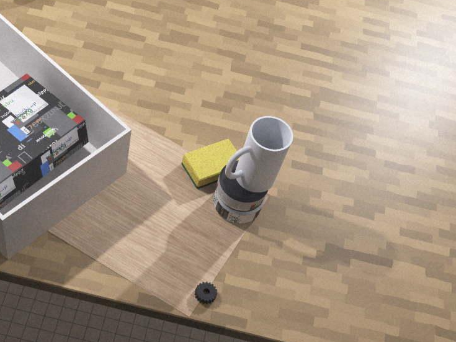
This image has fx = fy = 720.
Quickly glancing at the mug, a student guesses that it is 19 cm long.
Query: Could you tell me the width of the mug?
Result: 7 cm
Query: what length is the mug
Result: 13 cm
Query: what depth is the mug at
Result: 112 cm
